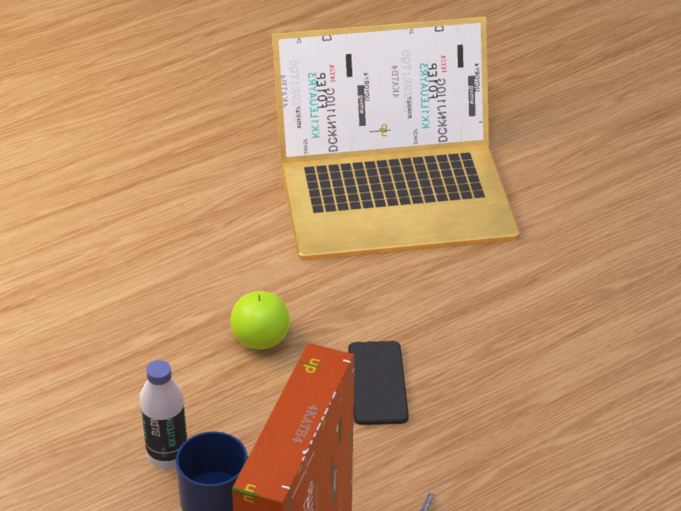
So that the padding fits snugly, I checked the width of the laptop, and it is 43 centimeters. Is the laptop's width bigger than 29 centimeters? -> Yes.
